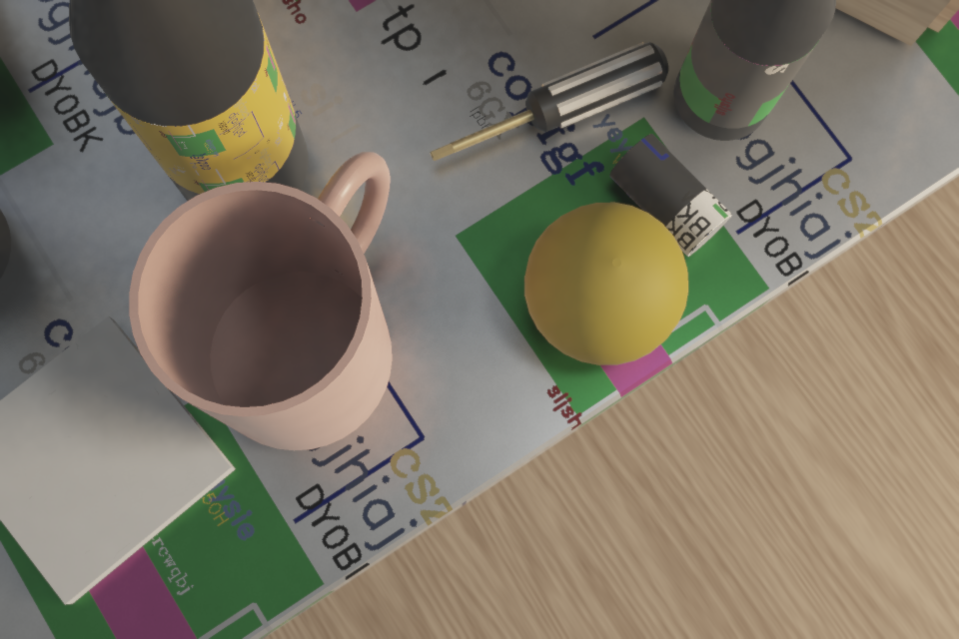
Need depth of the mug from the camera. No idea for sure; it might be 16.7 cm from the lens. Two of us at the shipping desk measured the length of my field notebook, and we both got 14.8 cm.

48.3 cm

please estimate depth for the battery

47.5 cm

